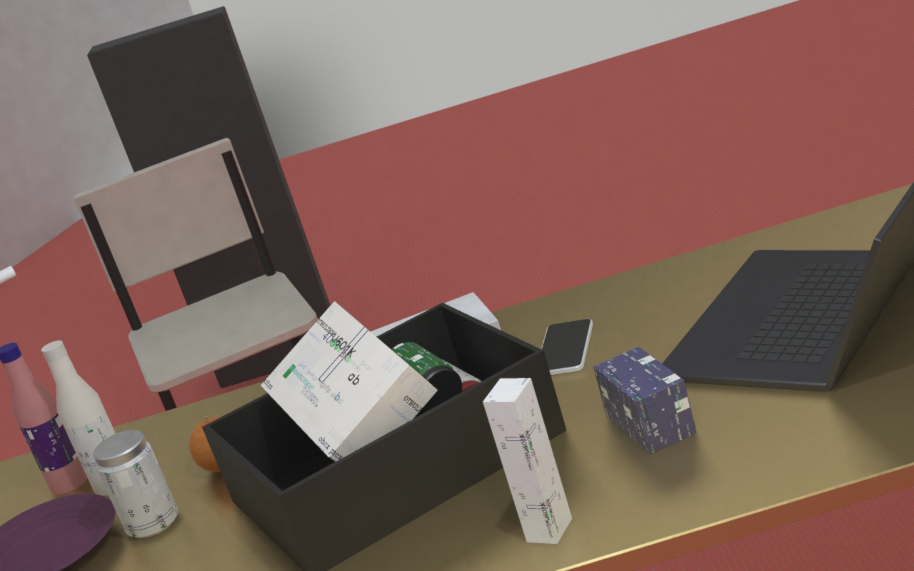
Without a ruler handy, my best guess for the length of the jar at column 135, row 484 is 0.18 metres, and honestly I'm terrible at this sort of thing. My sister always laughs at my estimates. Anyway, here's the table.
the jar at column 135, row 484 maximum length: 0.14 metres
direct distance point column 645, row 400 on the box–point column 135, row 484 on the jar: 0.67 metres
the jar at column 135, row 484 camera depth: 1.77 metres
